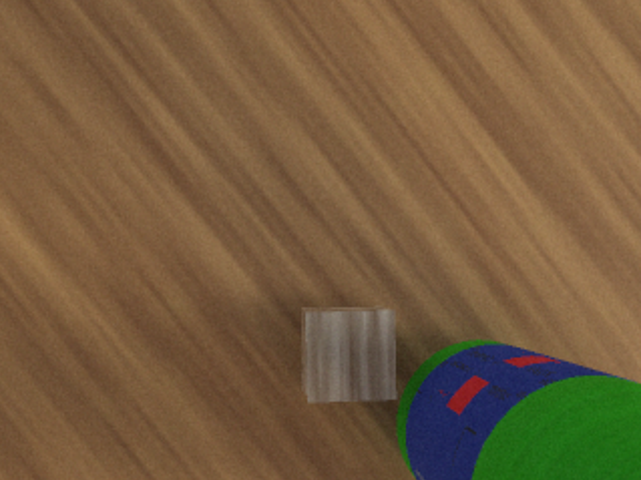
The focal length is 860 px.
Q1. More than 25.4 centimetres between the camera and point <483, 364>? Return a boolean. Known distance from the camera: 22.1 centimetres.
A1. False

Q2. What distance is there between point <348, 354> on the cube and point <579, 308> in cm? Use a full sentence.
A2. Point <348, 354> on the cube and point <579, 308> are 8.2 centimetres apart.

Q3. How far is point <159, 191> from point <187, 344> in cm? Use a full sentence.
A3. The straight-line distance between point <159, 191> and point <187, 344> is 4.8 centimetres.

